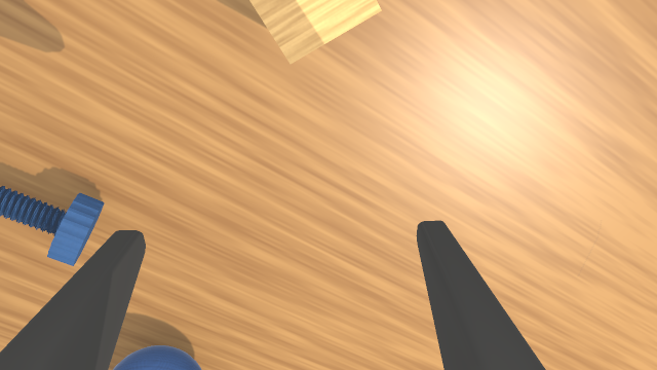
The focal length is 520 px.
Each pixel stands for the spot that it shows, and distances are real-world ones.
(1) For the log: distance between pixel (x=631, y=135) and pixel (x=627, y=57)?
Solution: 3.1 centimeters
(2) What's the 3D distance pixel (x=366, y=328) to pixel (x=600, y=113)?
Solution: 12.8 centimeters
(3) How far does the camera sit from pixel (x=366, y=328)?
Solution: 23.1 centimeters
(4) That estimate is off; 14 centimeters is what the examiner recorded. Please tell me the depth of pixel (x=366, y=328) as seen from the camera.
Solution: 14 centimeters
